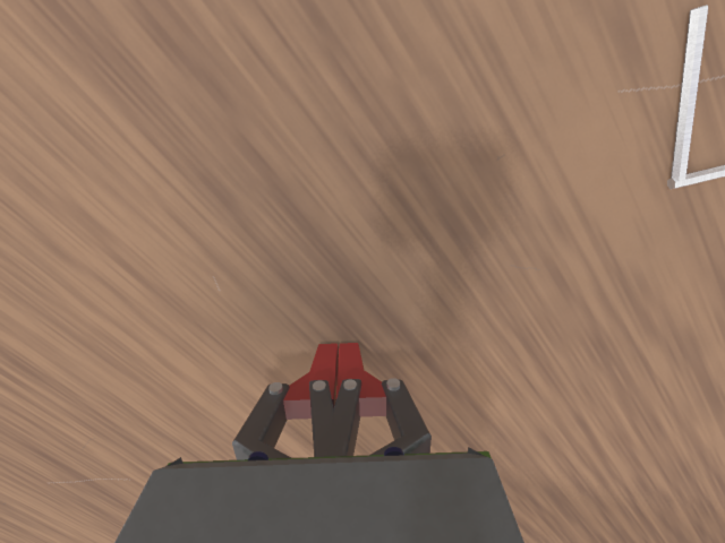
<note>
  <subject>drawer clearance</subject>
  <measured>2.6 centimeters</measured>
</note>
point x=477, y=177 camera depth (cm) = 12
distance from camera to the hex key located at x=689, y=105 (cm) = 11
